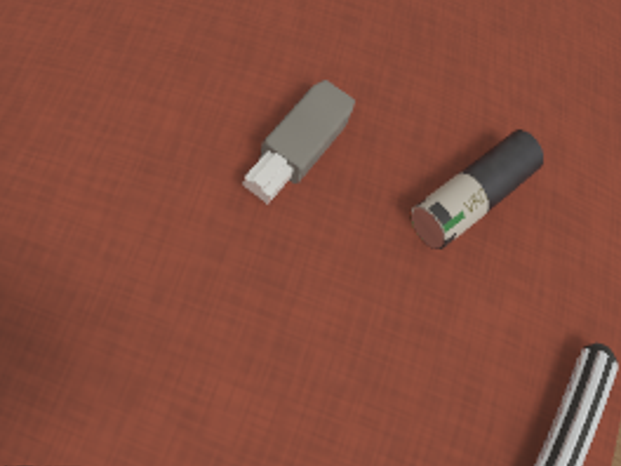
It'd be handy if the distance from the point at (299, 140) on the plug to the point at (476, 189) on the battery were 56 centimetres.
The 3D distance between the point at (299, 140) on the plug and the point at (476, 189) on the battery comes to 7 centimetres.
